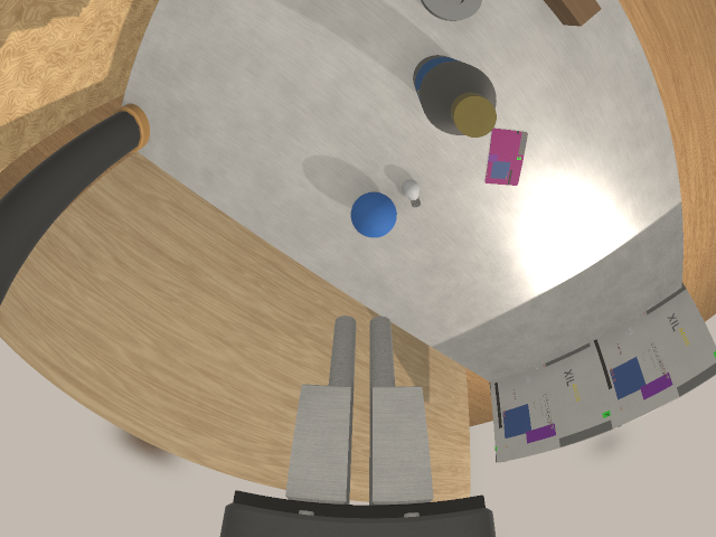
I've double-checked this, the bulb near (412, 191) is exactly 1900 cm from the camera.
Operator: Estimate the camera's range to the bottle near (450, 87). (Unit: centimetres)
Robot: 17.7 cm
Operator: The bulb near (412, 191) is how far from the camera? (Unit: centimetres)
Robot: About 38.8 cm, going by the photo. Is 1900 cm a typo?
